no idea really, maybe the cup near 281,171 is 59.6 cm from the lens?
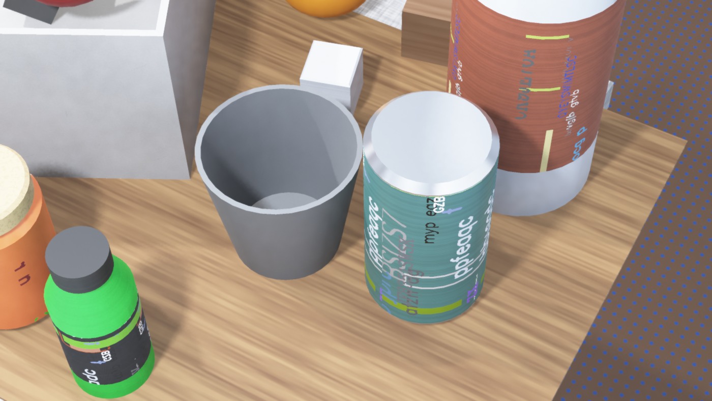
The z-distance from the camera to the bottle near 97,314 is 60.4 cm.
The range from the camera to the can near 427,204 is 59.8 cm.
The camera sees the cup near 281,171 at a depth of 72.7 cm.
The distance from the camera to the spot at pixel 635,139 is 76.4 cm.
